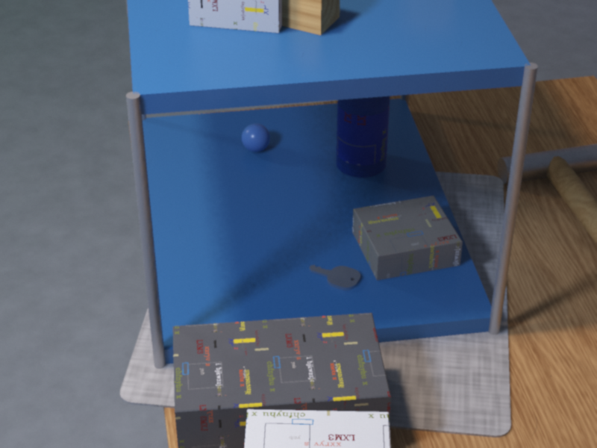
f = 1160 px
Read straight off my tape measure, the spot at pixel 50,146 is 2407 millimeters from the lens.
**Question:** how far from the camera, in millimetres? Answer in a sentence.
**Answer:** That's 2407 millimeters.

